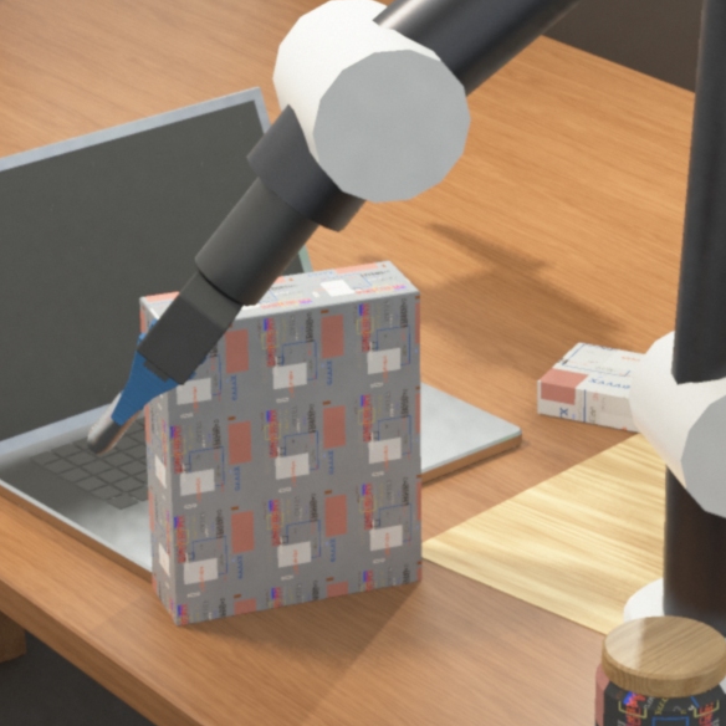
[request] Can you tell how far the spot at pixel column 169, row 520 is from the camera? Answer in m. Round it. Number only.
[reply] 2
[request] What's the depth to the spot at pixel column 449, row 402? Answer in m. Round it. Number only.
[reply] 2.3
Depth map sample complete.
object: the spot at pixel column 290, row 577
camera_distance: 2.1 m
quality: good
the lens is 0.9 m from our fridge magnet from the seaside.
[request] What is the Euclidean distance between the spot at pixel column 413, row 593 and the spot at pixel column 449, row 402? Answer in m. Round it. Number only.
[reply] 0.3
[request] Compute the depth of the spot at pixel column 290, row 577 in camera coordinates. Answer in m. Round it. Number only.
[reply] 2.1
